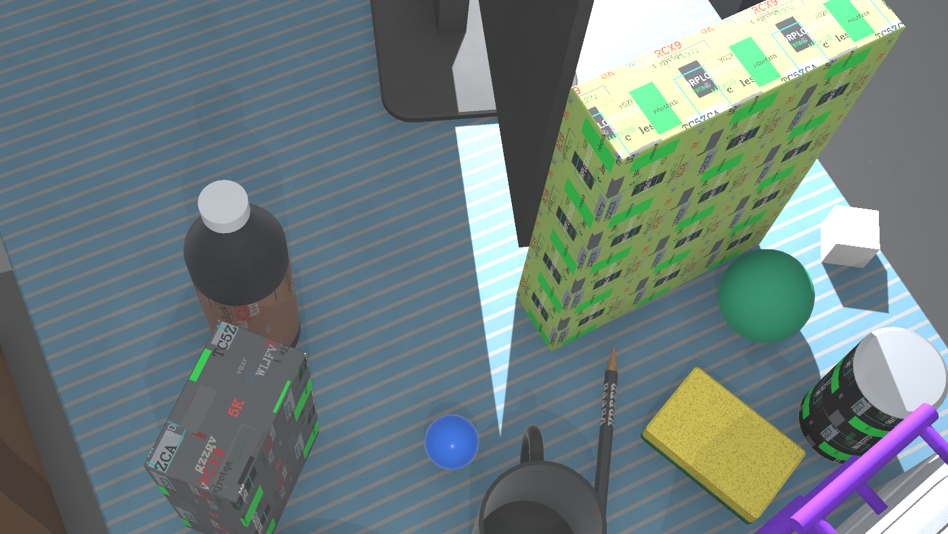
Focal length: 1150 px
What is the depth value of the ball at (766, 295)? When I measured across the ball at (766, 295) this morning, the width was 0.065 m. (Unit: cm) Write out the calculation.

Physical span = 6.5 cm, as given
Edges: (718, 295), (814, 295)
Span in the image = 814 - 718 = 96 px
Distance from the camera = focal length * physical span / span in the image = 1150 * 6.5 / 96 = 77.9 cm
